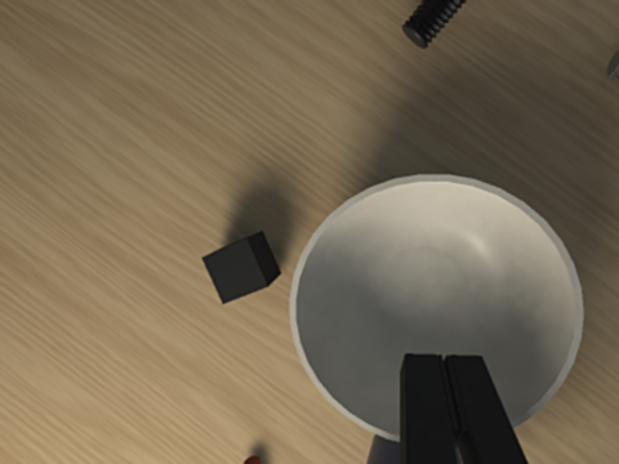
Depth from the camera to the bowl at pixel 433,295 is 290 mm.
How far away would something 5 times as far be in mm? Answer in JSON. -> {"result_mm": 1450}
